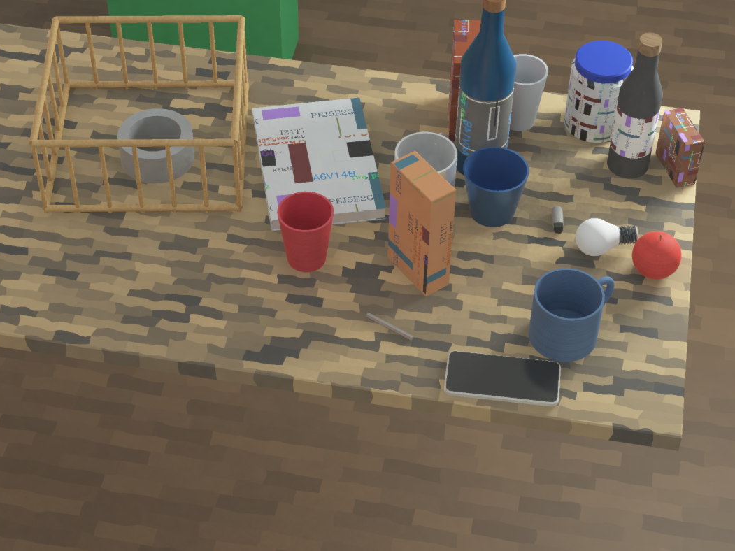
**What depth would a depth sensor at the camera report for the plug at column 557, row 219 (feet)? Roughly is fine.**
Roughly 7 feet.

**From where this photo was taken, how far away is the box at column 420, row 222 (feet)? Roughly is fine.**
Roughly 7 feet.

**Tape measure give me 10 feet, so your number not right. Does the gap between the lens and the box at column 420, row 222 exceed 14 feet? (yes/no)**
No.

